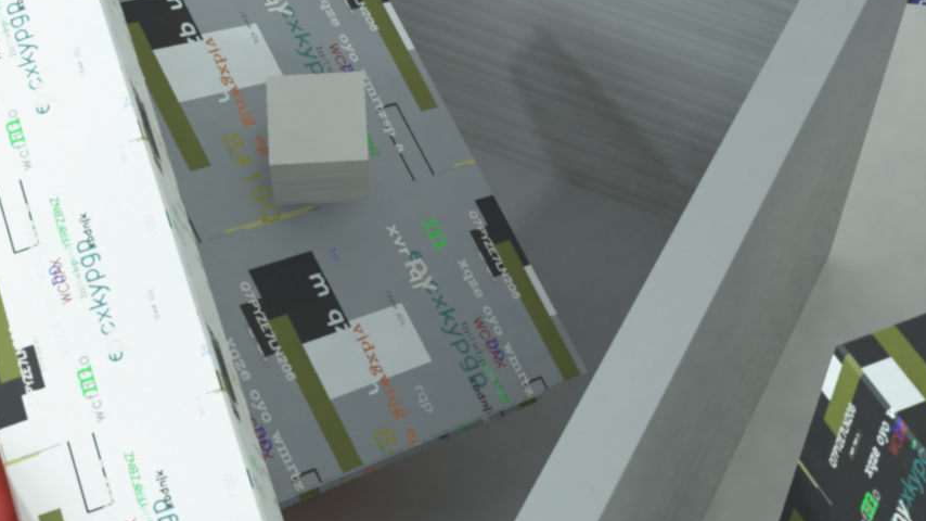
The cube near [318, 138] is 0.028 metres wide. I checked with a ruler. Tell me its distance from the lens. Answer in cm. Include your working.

True span = 2.8 cm (your figure)
Endpoints: (269, 140), (366, 135)
Span in pixels = √((366 − 269)² + (140 − 135)²) = 97 px
Focal length ≈ 2060 px
Distance from the camera = focal length × true span / span in pixels = 2060 × 2.8 / 97 = 59.5 cm
